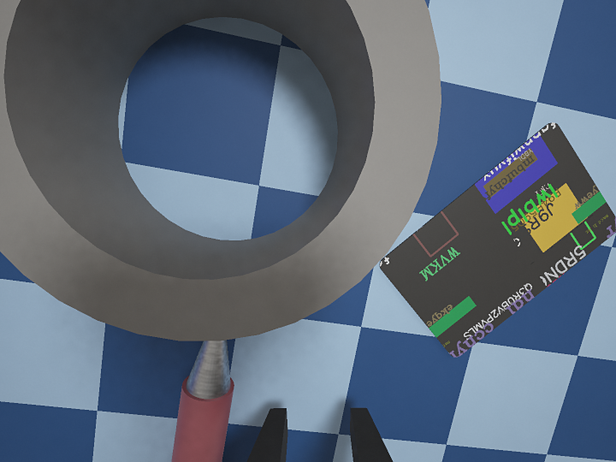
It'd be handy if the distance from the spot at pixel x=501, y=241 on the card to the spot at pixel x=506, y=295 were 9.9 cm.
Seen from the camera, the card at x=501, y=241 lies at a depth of 13.2 cm.
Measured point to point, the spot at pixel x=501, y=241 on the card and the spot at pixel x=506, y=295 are 2.3 cm apart.
